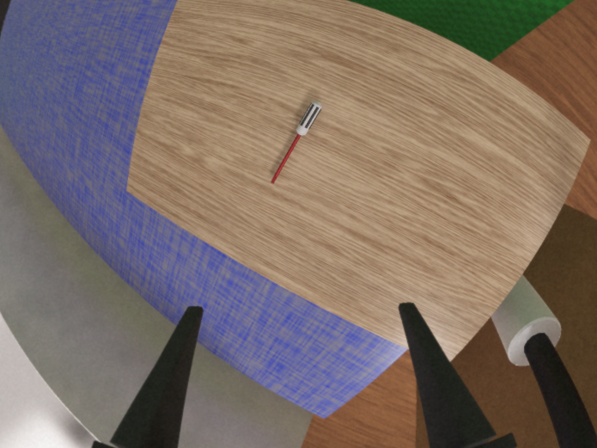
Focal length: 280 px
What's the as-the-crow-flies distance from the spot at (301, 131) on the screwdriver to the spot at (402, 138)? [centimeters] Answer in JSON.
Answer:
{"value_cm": 11}
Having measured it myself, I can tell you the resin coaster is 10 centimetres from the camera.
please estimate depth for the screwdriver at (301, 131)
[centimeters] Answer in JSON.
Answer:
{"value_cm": 29.3}
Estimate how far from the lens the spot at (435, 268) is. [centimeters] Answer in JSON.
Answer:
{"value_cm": 30.3}
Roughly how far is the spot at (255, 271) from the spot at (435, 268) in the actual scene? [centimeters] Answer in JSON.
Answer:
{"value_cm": 23.6}
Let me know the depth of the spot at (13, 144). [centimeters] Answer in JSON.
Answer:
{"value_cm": 58.8}
